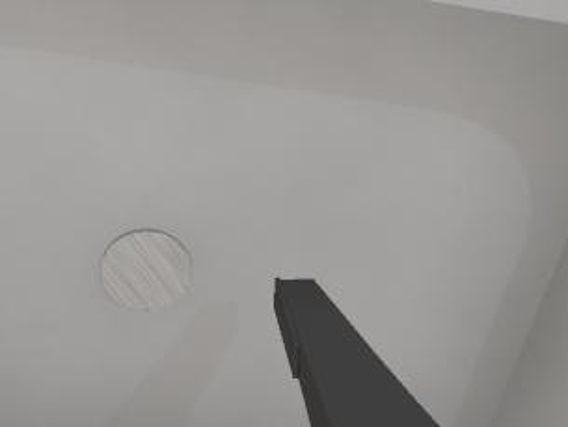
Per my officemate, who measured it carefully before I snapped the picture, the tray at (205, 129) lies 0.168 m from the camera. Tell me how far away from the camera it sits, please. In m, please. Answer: It's 0.168 m away.
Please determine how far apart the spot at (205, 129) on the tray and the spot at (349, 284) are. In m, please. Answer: 0.059 m
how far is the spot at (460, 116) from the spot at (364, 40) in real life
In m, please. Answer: I get 0.032 m.
